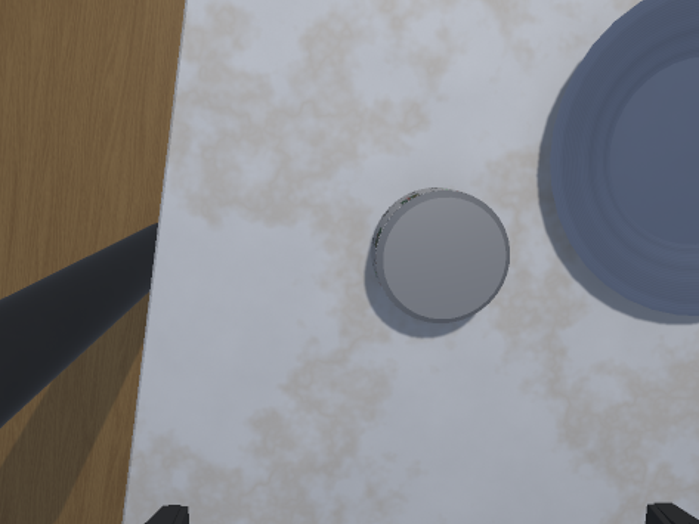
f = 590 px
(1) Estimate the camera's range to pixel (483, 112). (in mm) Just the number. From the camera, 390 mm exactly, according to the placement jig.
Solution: 390
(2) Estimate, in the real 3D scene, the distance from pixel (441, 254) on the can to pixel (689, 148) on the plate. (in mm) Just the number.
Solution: 187
